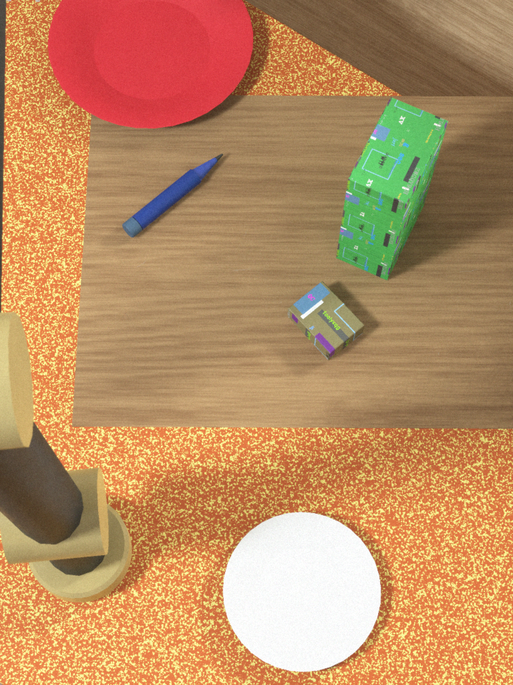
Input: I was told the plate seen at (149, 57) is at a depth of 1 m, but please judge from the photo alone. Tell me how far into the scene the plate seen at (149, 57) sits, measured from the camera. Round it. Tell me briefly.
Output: Roughly 1.34 m.
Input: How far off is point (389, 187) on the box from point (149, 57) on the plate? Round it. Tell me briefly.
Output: It's about 0.39 m.
